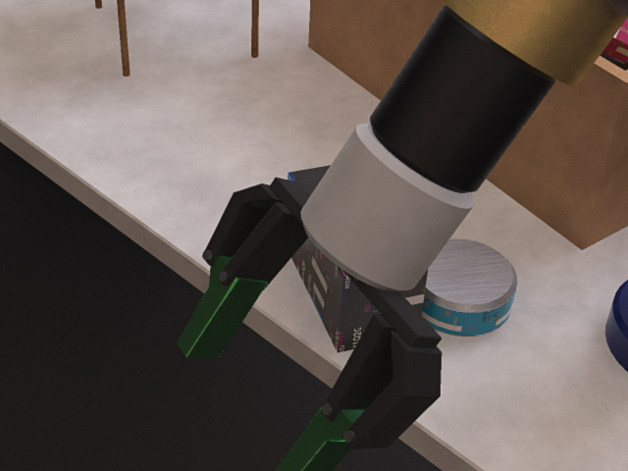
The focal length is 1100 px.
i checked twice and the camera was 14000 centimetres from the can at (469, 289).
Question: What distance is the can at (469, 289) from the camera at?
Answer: 14000 centimetres can't be right. It looks like about 85.3 centimetres.

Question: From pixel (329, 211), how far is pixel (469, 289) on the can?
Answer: Looks like 44.6 centimetres.

